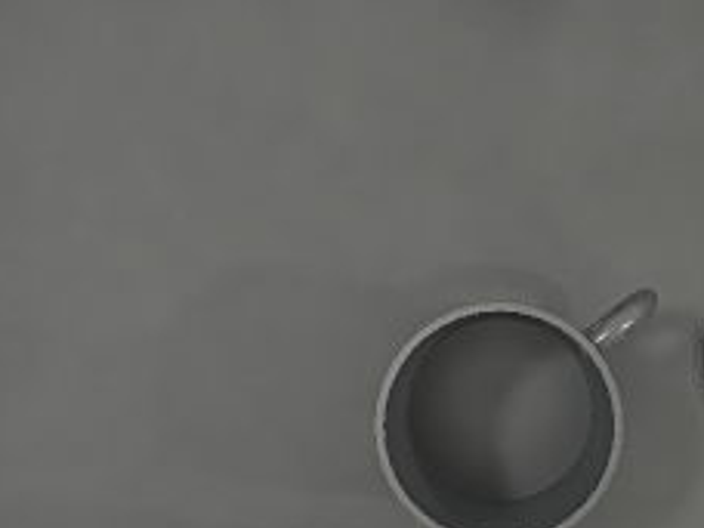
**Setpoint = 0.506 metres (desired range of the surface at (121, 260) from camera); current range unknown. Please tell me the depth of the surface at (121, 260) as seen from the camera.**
The camera is 0.456 metres from the surface at (121, 260).

